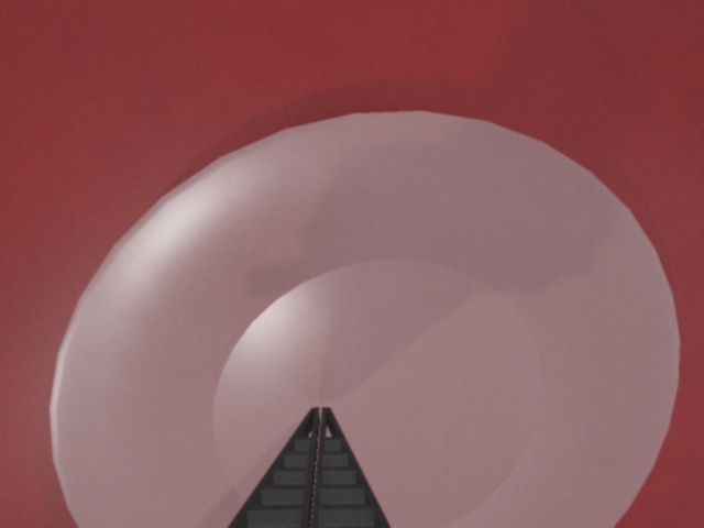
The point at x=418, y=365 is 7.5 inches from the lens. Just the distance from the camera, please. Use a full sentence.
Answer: The depth of the point at x=418, y=365 is 7.5 inches.
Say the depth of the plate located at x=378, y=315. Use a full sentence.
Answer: The depth of the plate located at x=378, y=315 is 7.1 inches.
